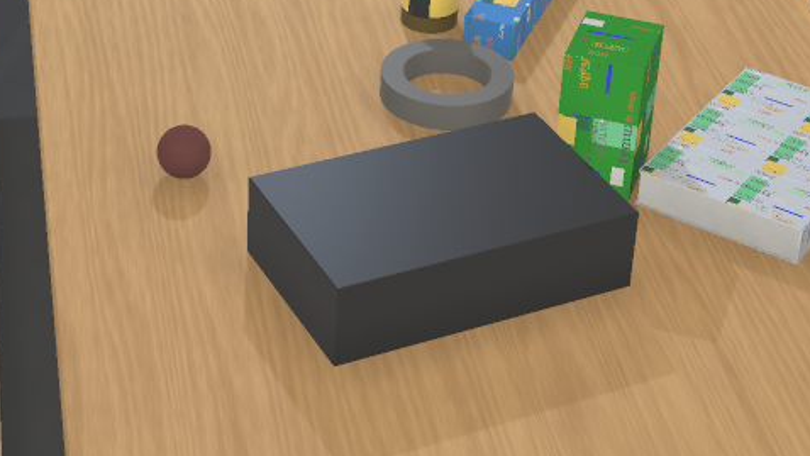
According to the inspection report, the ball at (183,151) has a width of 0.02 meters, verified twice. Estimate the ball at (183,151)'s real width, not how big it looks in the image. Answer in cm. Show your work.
Real size ≈ 2.0 cm (your figure)
No estimate is needed, so the answer is 2.0 cm.
